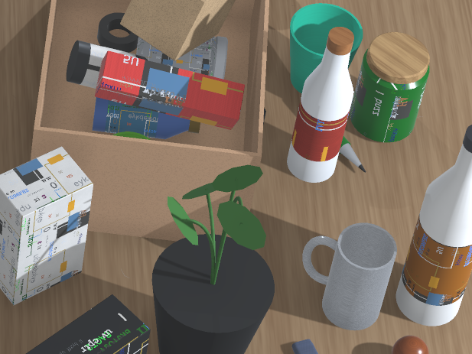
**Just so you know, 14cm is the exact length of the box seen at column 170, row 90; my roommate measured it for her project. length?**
14cm

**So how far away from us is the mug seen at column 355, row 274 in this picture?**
221cm

